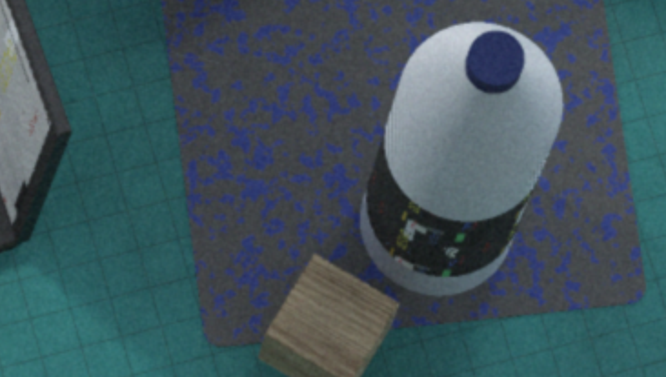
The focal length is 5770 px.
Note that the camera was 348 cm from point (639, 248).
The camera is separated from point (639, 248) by 348 cm.
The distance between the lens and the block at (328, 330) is 339 cm.
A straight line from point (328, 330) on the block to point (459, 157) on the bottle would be 21 cm long.
